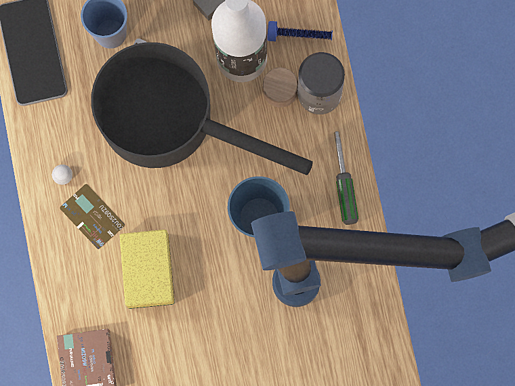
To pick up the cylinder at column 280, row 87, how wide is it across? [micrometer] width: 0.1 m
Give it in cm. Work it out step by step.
Physical span ≈ 10.0 cm, as given
Answer: 10.0 cm
